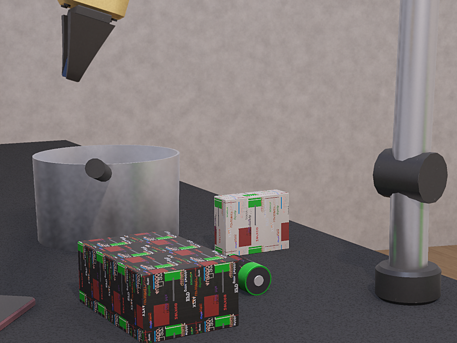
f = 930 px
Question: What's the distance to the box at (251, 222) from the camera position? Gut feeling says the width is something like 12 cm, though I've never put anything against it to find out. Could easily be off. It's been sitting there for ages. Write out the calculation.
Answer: Physical span ≈ 9.8 cm
Edge pixels: (214, 223), (288, 222)
Span in the image = sqrt((288 - 214)^2 + (223 - 222)^2) = 74 px
Depth = focal length * physical span / span in the image = 930 * 9.8 / 74 = 123.2 cm
